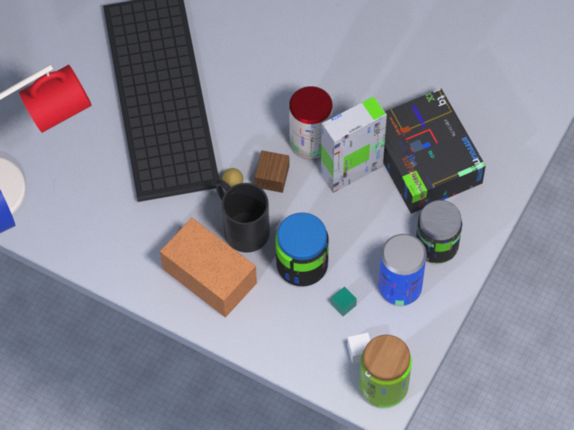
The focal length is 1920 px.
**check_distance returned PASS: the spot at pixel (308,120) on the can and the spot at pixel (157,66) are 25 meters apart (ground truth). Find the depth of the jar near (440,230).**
2.83 meters

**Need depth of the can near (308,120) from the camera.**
2.89 meters

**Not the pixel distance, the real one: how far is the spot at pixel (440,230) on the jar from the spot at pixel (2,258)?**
1.24 meters

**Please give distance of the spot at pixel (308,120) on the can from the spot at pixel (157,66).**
Roughly 0.31 meters. The 25 meters figure must have the wrong number or unit.

